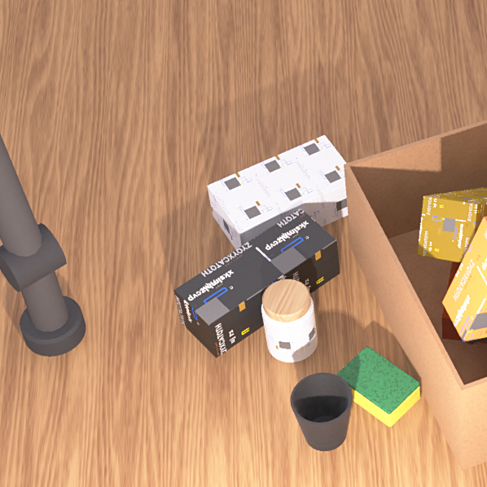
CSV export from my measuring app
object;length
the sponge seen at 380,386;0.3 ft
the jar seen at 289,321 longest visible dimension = 0.3 ft
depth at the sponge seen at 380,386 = 5.7 ft
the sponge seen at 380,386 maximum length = 0.3 ft
